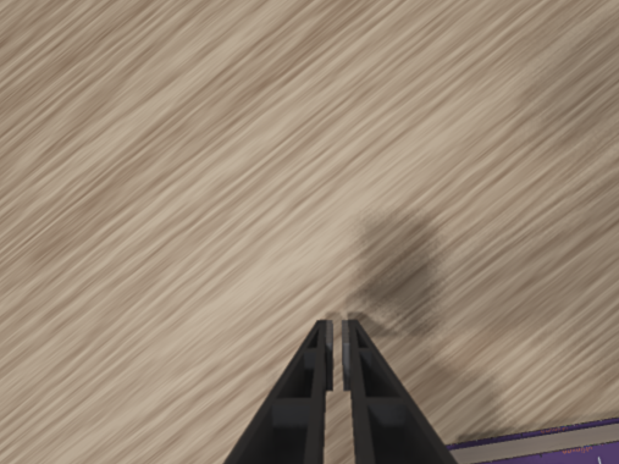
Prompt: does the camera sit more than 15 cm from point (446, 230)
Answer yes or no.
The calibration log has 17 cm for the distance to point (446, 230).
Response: yes

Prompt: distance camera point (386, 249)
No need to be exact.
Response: 17 cm

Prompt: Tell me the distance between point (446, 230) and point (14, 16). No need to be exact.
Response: 27 cm

